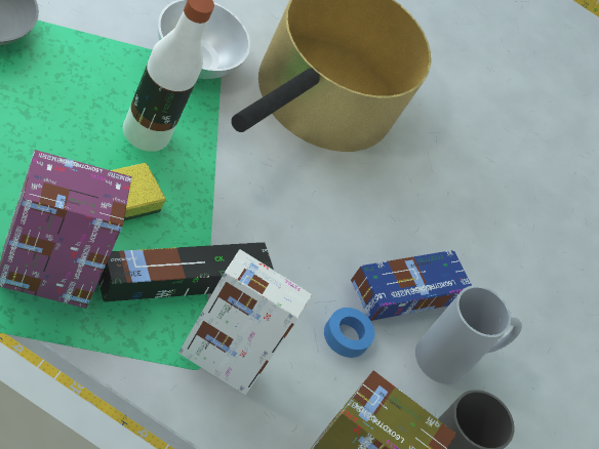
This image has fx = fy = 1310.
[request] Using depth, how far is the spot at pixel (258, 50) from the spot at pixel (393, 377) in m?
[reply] Approximately 0.5 m
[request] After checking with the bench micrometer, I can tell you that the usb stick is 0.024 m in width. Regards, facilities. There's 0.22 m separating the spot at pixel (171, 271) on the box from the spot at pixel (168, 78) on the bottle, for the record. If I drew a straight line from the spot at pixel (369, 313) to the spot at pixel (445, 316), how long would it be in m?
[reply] Approximately 0.1 m
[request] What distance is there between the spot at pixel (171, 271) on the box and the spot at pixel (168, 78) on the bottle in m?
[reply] 0.22 m
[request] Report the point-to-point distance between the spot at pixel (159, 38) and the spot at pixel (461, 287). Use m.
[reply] Approximately 0.49 m
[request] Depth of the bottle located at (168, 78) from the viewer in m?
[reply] Approximately 1.49 m
